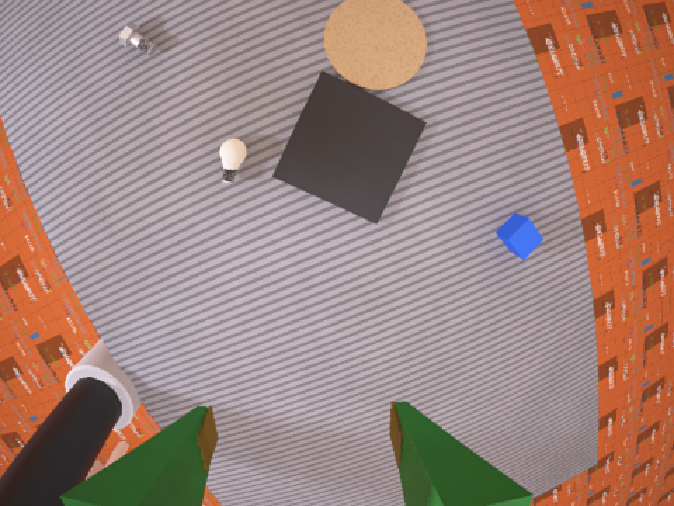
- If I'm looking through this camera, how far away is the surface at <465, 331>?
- It's about 39.9 centimetres away.
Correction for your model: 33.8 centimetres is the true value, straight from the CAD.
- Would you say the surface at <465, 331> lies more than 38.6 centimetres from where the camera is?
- no
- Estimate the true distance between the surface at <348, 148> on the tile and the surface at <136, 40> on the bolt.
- Straight line: 18.1 centimetres.
